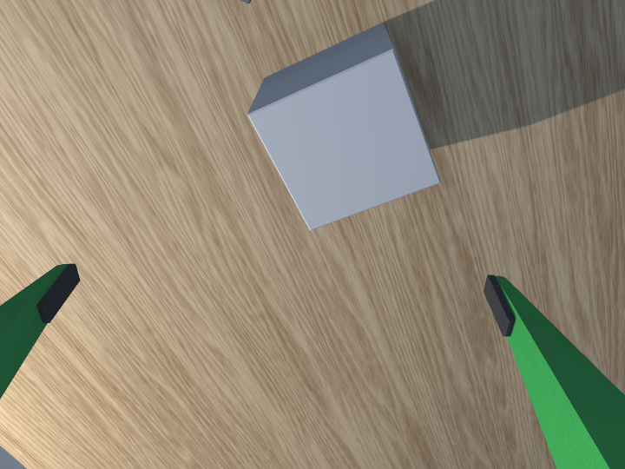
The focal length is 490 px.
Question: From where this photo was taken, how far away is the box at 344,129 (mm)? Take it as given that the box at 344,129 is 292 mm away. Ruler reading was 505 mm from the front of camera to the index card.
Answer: 292

